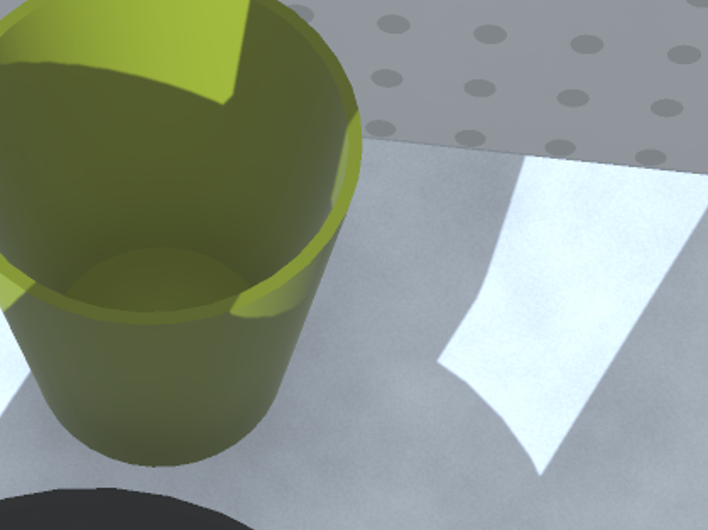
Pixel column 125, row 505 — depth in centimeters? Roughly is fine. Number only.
52
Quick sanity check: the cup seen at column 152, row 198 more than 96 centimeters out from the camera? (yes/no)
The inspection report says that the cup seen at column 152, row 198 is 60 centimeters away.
No
